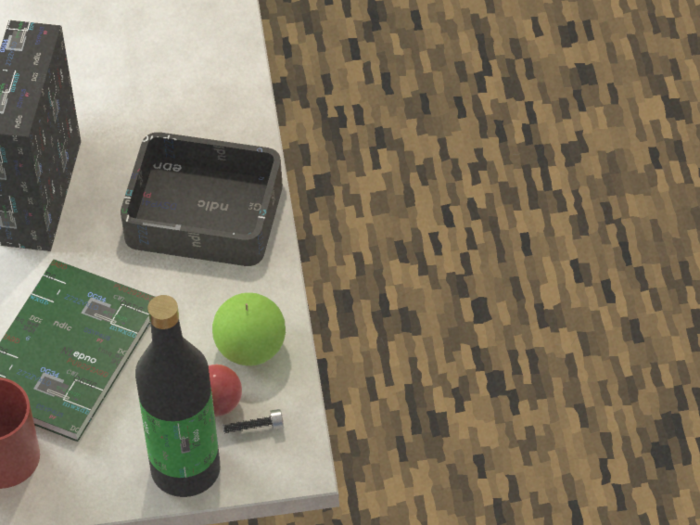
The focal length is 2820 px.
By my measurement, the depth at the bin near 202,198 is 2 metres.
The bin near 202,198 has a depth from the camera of 2 metres.
